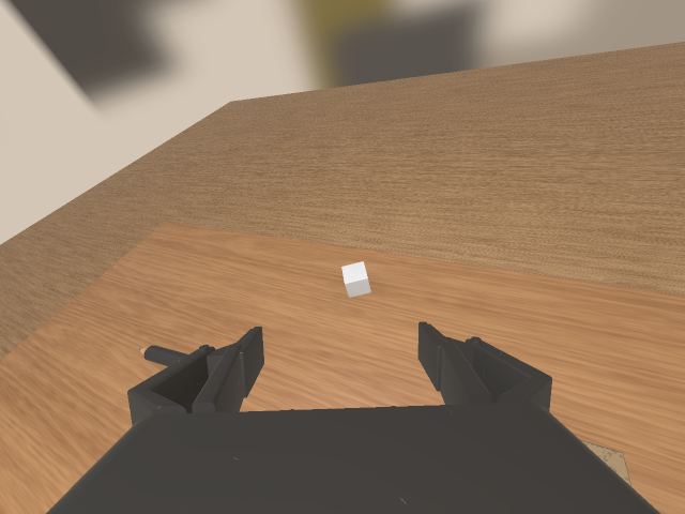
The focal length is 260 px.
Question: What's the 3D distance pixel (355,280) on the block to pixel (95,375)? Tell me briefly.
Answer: Somewhere around 315 mm.

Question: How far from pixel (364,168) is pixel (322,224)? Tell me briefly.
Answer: Somewhere around 763 mm.

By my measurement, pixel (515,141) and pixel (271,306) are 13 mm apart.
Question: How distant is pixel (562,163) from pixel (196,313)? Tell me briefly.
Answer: Estimated: 2355 mm.

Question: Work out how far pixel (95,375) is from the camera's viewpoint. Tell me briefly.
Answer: Estimated at 301 mm.

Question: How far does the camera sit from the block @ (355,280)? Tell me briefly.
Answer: Its depth is about 281 mm.

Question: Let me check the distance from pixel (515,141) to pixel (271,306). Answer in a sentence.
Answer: About 2518 mm, going by the photo. Is 13 mm a typo?

